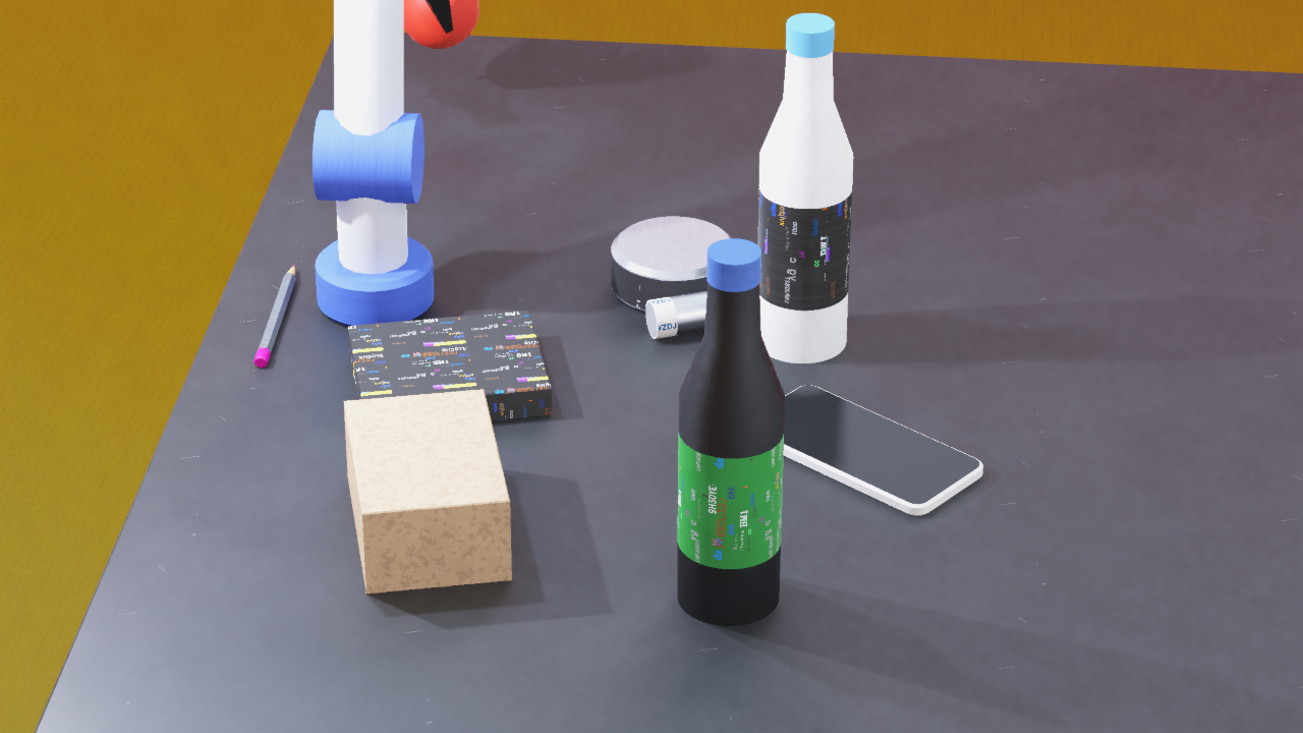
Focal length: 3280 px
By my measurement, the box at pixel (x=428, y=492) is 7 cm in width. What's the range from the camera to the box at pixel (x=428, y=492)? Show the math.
Actual size ~ 7.0 cm (as stated)
Edges: (352, 497), (505, 483)
Size in pixels = sqrt((505 - 352)**2 + (497 - 483)**2) = 154 px
Depth = focal length * actual size / size in pixels = 3280 * 7.0 / 154 = 149.1 cm
